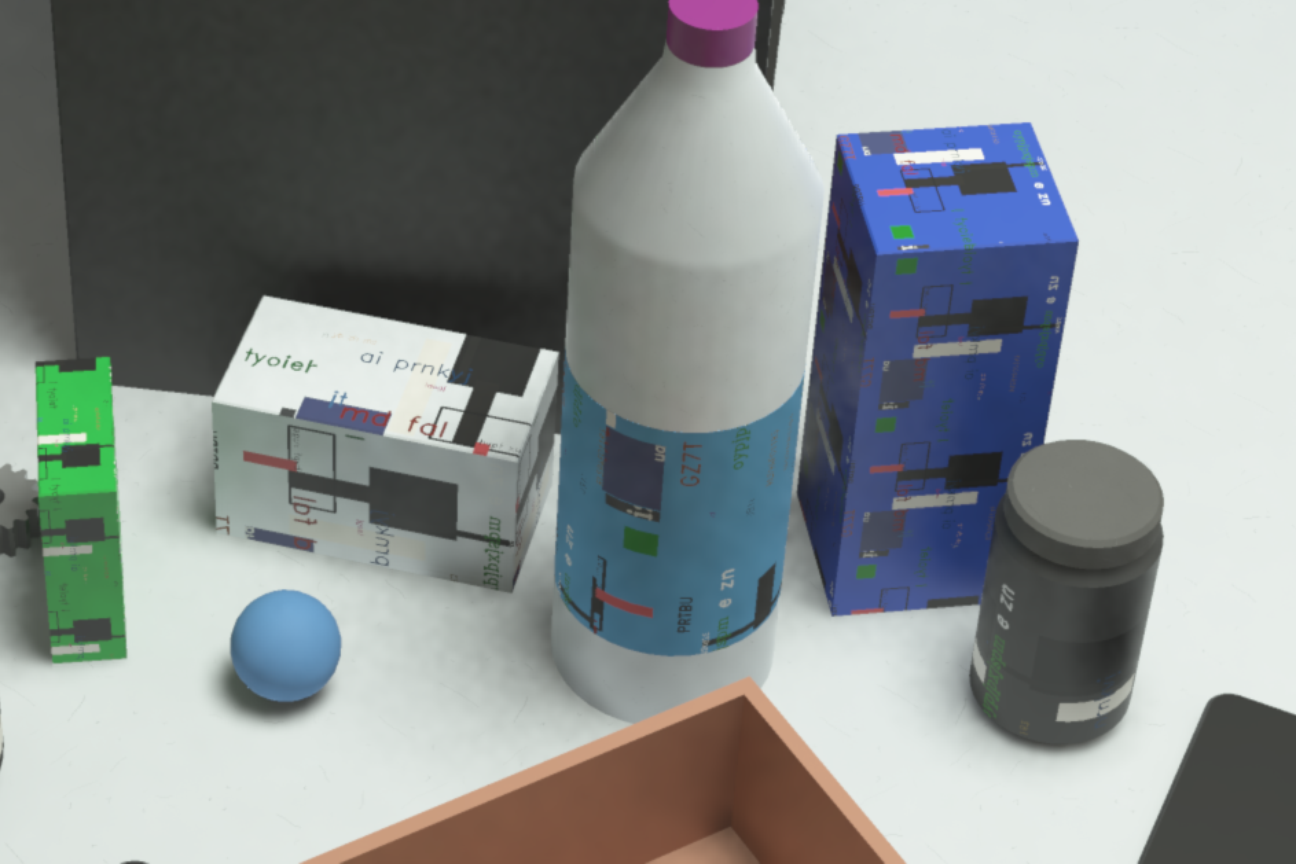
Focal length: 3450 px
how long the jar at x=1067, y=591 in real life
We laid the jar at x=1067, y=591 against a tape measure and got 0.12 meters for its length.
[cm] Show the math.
Actual size ≈ 12.0 cm, as given
Answer: 12.0 cm
